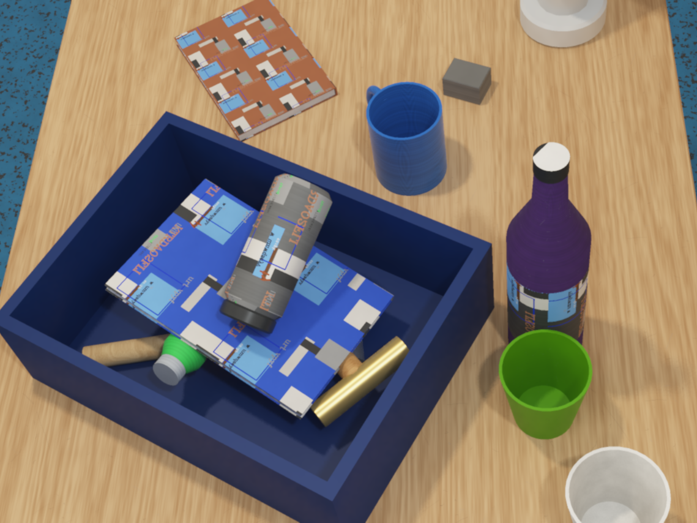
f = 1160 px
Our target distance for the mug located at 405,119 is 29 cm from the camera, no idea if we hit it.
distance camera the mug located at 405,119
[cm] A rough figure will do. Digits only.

134

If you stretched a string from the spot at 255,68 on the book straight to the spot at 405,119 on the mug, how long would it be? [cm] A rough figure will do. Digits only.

23

